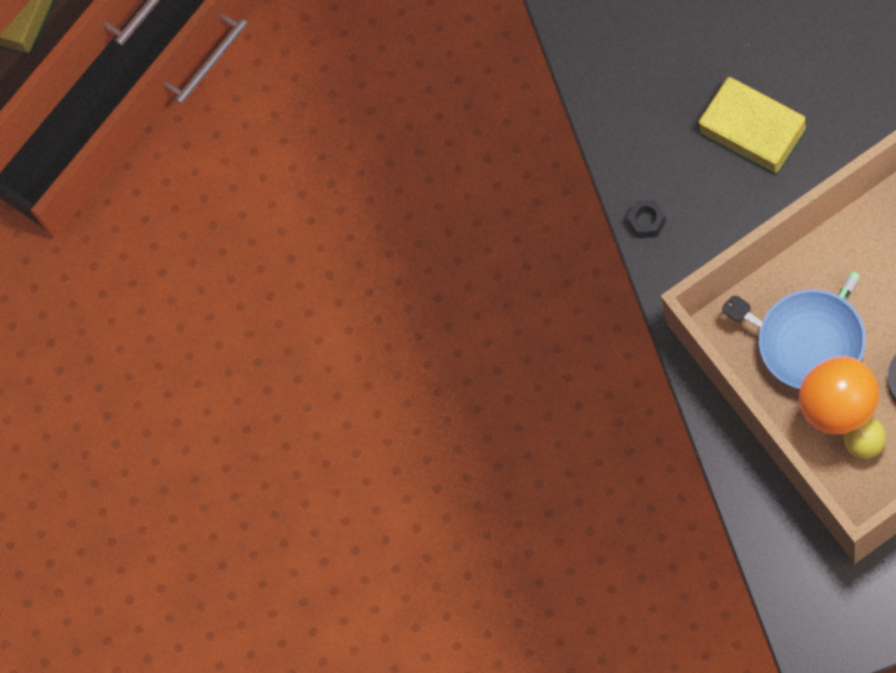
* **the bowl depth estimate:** 2.59 meters
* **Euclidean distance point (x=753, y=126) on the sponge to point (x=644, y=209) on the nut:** 0.13 meters
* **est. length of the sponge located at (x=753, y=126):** 0.09 meters
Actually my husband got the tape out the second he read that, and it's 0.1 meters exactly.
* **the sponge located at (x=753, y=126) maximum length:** 0.1 meters
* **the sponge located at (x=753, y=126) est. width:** 0.07 meters
